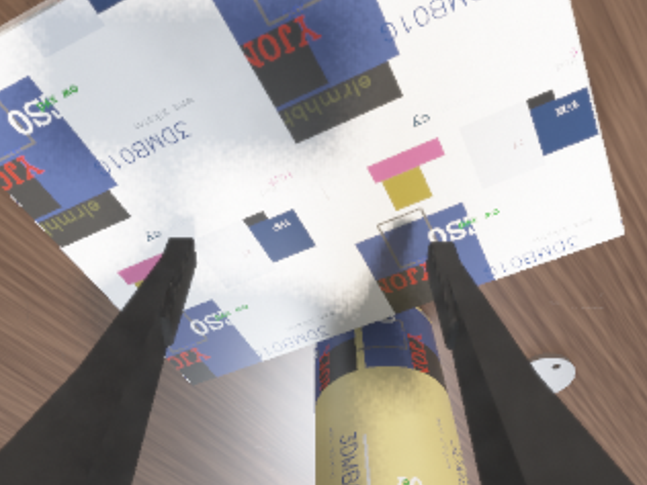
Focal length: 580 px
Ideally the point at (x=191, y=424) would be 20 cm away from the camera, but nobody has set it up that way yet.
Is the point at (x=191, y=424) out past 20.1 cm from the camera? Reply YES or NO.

YES.

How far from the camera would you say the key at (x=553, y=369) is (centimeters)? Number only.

28

